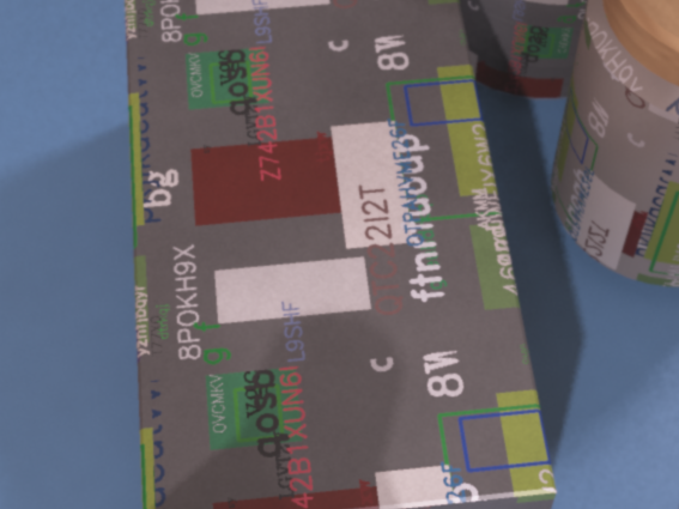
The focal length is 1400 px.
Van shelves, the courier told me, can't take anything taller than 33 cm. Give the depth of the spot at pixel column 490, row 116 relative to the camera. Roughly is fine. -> about 44 cm
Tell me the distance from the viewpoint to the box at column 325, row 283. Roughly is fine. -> about 33 cm
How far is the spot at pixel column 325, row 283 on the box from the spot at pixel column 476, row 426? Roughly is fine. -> about 5 cm
